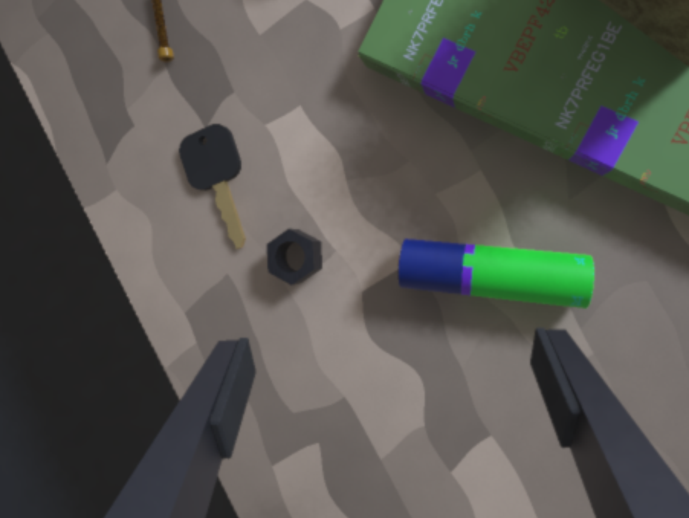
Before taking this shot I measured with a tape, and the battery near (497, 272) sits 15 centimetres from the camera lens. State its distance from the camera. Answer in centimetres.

15cm

